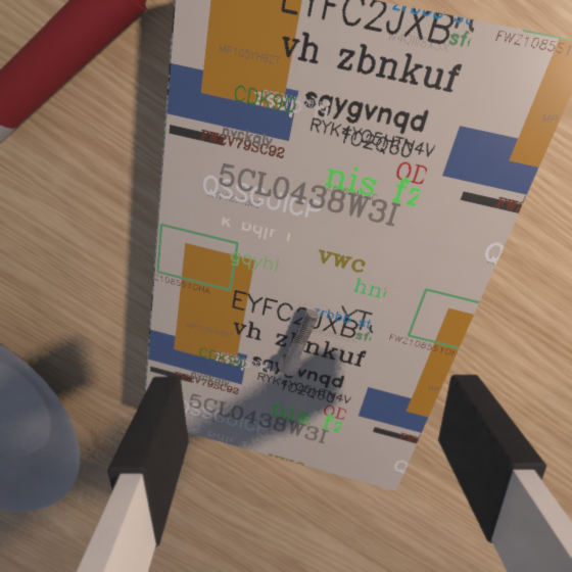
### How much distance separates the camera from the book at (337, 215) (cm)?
15 centimetres

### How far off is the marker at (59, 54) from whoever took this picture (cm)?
15.8 centimetres

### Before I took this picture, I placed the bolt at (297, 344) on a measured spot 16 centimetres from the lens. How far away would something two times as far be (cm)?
32 centimetres

